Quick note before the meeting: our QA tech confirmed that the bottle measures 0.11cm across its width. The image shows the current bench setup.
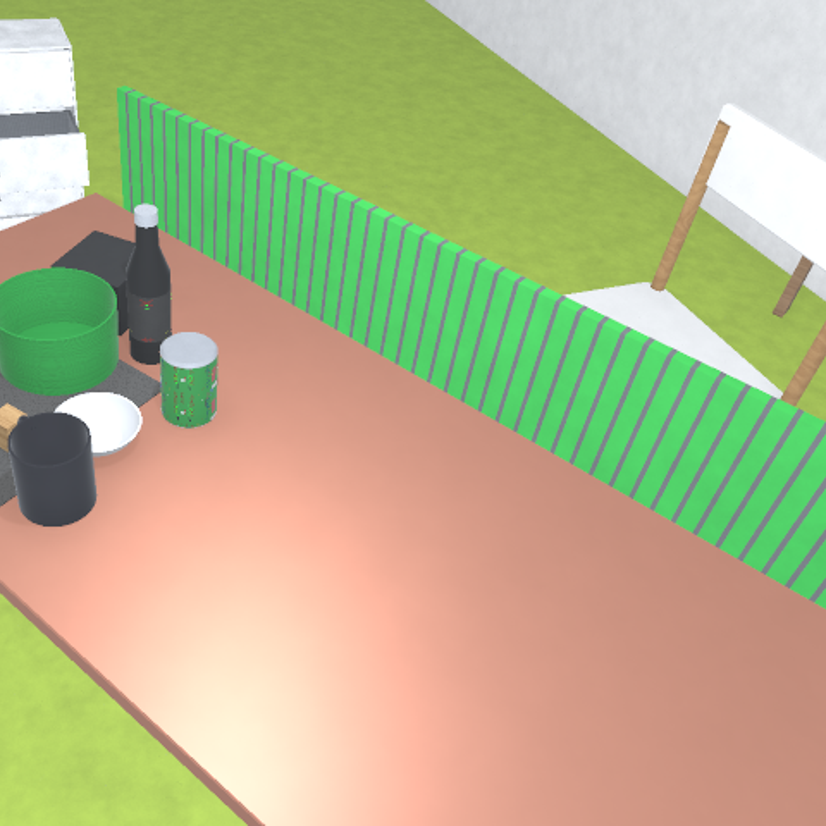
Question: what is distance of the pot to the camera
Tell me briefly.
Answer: The pot sits about 129.3cm away.

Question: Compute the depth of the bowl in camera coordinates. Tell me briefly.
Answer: It's about 116.7cm away.

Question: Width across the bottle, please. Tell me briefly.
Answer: It looks closer to 5.7cm, so I'd double-check that 0.11cm.

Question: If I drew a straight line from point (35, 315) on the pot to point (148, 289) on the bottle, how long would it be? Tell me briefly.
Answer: Roughly 21.4cm.

